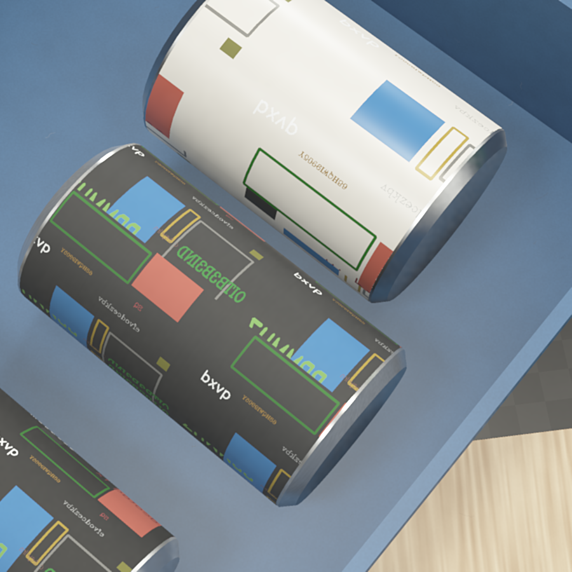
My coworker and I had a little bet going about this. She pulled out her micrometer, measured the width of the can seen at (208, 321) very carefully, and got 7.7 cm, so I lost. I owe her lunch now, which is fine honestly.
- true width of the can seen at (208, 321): 7.7 cm.
